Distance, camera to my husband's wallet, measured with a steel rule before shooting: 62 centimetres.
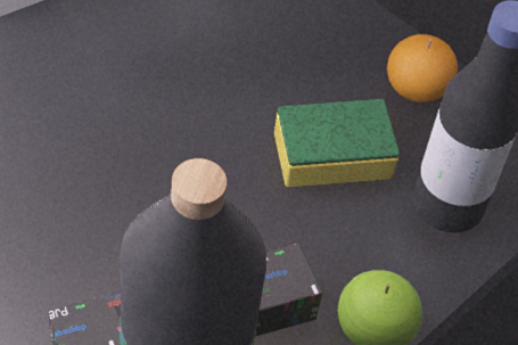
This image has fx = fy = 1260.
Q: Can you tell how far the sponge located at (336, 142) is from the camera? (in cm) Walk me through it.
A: Real size: about 9.8 cm
Endpoints: (278, 147), (395, 138)
Size in pixels = sqrt((395 - 278)^2 + (147 - 138)^2) = 117 px
Distance = focal length * real size / size in pixels = 1260 * 9.8 / 117 = 105.5 cm
